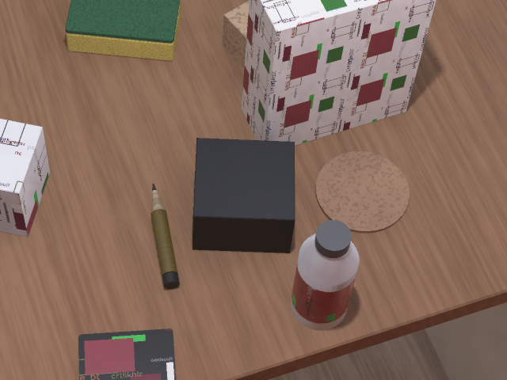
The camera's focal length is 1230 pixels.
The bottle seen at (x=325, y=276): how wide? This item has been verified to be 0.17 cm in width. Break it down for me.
0.17 cm can't be right, so I'll go by the picture.
Distance from the camera ≈ 106.7 cm
Endpoints: (296, 267), (353, 282)
Apparent span = √((353 − 296)² + (282 − 267)²) = 59 px
True span = distance from the camera × apparent span ÷ focal length = 106.7 × 59 ÷ 1230 = 5.1 cm
